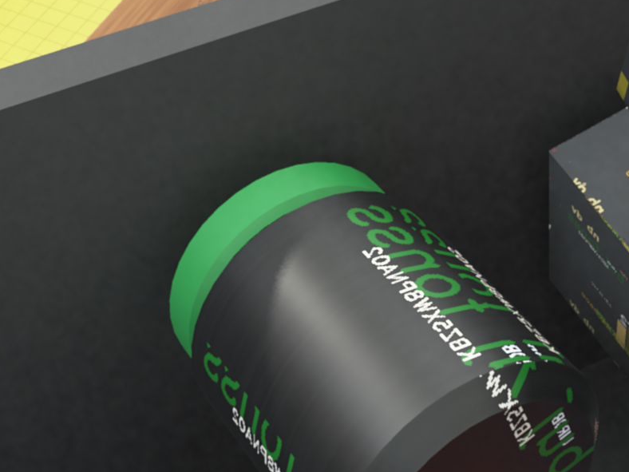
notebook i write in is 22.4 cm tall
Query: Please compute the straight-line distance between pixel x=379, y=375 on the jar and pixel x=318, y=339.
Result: 1.9 cm
